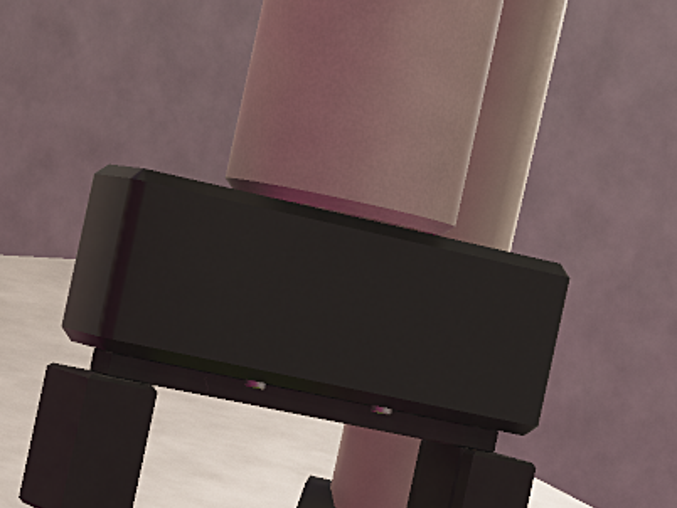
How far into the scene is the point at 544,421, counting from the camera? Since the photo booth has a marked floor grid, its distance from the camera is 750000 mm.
Roughly 4422 mm. The 750000 mm figure must have the wrong number or unit.
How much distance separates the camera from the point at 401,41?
Approximately 767 mm
